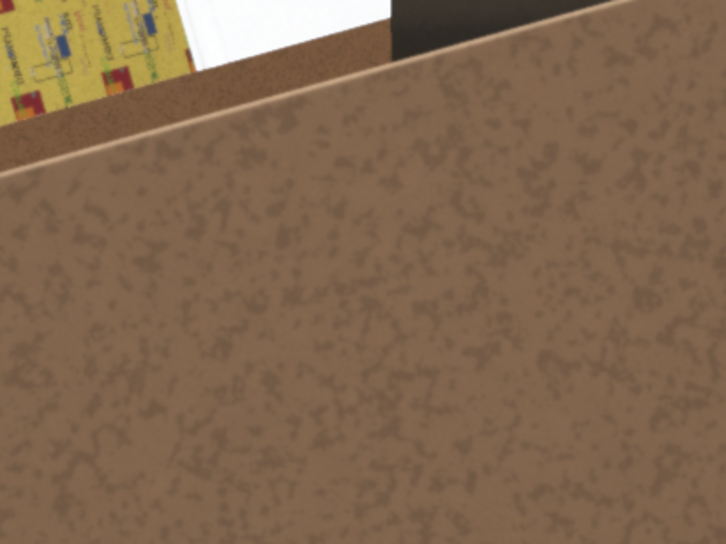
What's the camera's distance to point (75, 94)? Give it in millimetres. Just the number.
4361
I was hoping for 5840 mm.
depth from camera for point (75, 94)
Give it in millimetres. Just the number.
4361
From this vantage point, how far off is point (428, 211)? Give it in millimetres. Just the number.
125
